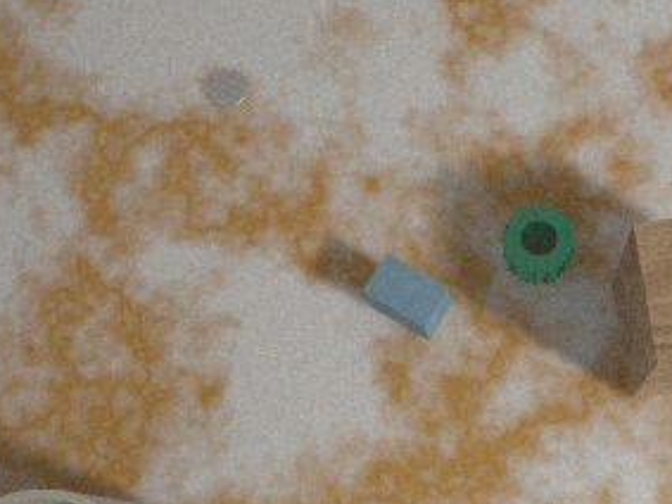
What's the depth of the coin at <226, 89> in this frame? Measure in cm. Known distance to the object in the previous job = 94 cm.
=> 48
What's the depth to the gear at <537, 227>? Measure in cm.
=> 43
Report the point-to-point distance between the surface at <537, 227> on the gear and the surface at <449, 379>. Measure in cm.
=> 7
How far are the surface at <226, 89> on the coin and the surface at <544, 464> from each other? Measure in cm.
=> 22
